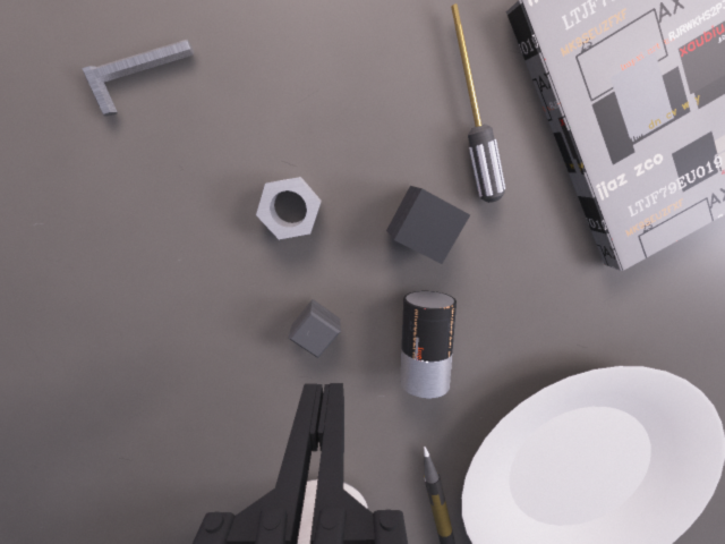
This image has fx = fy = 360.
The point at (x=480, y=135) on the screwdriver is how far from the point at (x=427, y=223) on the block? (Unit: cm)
6
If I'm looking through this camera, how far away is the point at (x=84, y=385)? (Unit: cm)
24.6
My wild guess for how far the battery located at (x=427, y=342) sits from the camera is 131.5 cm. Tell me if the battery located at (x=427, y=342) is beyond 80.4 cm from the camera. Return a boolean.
False
